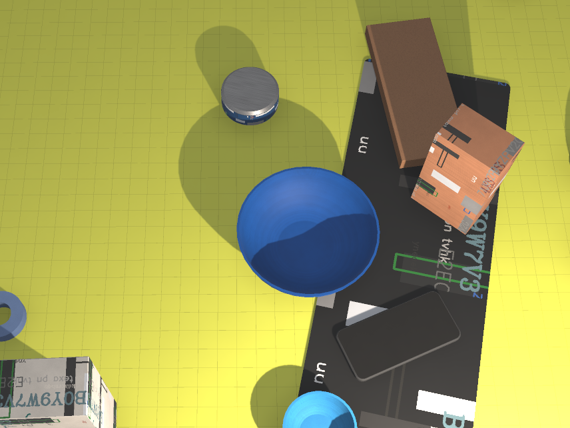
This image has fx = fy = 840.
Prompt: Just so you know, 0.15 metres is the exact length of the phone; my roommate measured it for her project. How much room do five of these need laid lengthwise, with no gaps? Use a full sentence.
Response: It works out to 0.75 metres.

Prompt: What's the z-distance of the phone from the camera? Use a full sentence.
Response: The z-distance from the camera to the phone is 1.08 metres.

